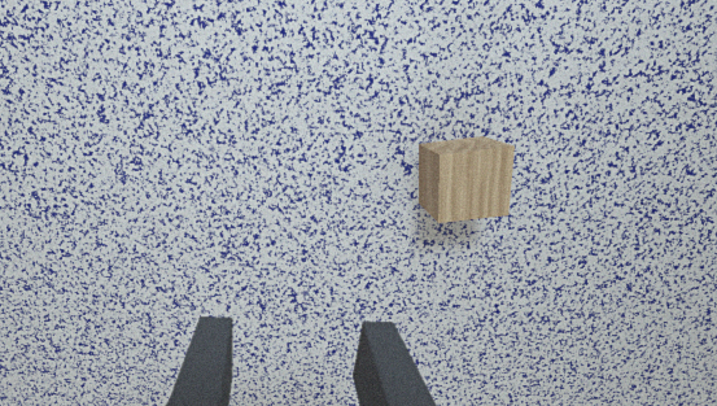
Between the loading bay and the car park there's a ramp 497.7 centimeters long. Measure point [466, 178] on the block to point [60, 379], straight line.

It's about 30.5 centimeters.

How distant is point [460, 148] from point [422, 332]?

Around 13.1 centimeters.

